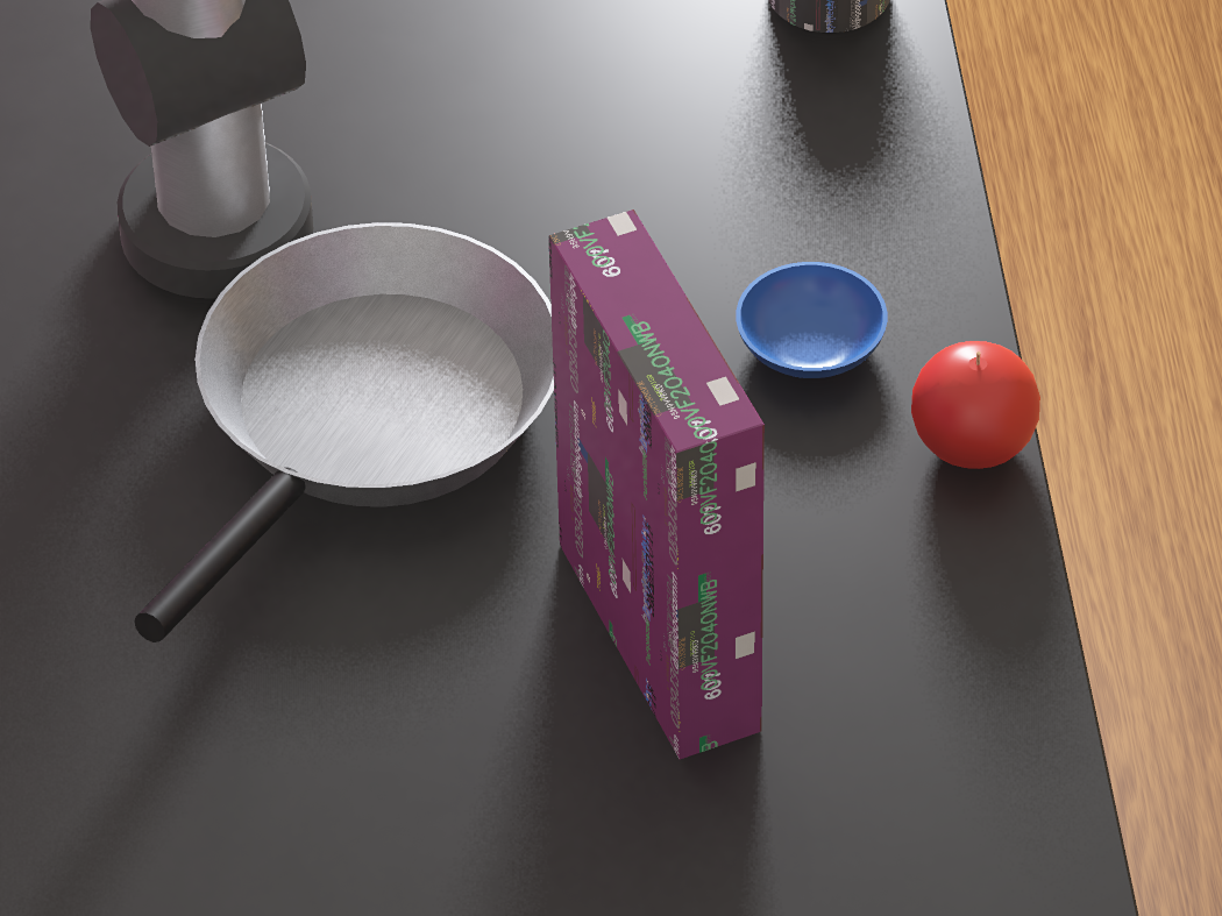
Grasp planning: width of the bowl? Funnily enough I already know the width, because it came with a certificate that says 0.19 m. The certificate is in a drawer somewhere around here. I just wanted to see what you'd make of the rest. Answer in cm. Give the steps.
Real size = 19.0 cm, as given
Answer: 19.0 cm
